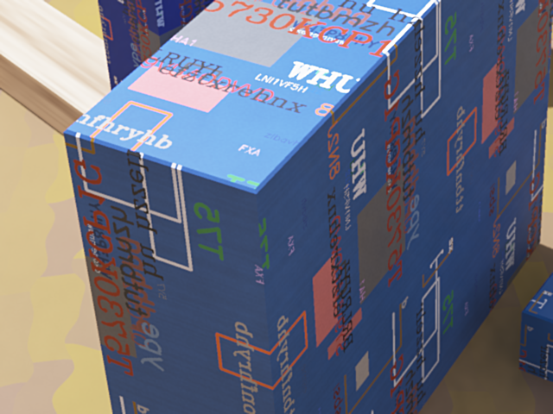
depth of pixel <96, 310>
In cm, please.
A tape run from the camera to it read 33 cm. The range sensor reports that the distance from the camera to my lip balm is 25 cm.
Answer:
33 cm.
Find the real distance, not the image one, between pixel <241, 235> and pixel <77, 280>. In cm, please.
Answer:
16 cm.
